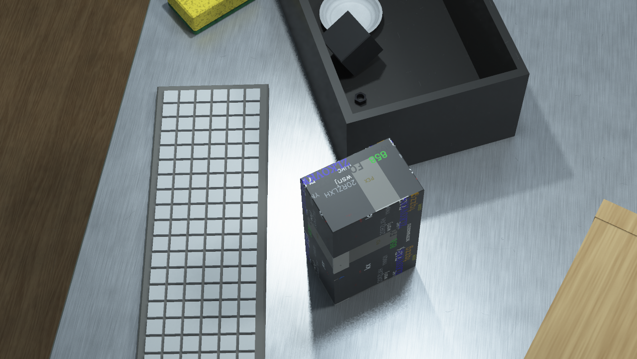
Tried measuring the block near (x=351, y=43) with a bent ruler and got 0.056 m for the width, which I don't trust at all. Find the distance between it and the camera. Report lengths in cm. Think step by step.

Actual size ≈ 6.1 cm
Endpoints: (333, 24), (368, 62)
Size in pixels = √((368 − 333)² + (62 − 24)²) = 52 px
Focal length ≈ 1090 px
Distance from the camera = focal length × actual size ÷ size in pixels = 1090 × 6.1 ÷ 52 = 127.9 cm
